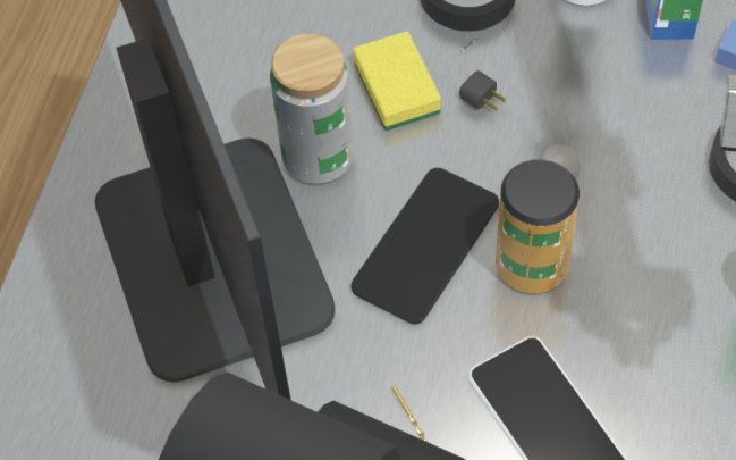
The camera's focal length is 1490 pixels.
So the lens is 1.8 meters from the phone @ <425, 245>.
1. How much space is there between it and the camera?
1.8 meters
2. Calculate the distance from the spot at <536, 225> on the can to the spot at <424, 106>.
0.32 meters
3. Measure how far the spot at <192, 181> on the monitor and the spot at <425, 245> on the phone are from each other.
0.32 meters
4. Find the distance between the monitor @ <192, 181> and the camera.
1.63 meters
